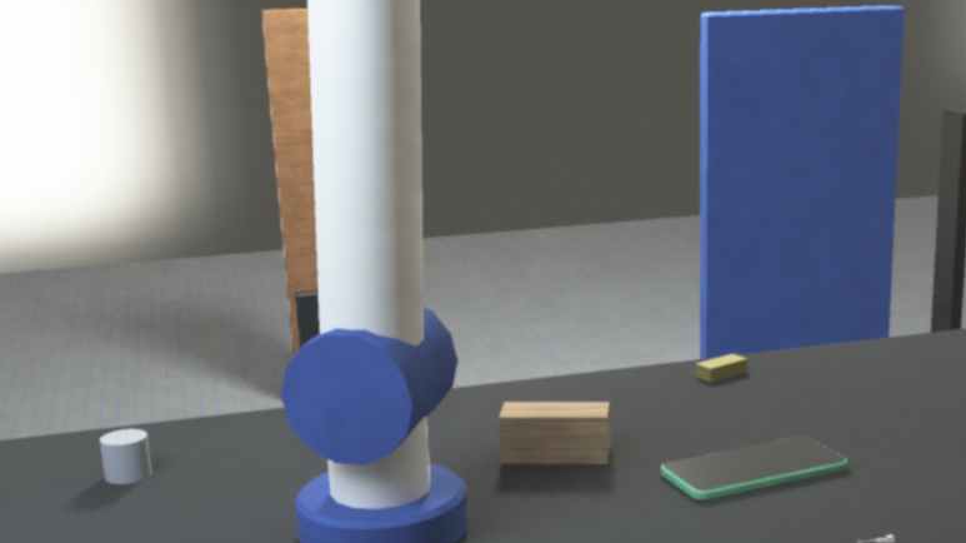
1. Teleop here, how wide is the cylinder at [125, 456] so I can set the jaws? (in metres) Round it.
0.04 m
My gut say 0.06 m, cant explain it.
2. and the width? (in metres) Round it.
0.04 m
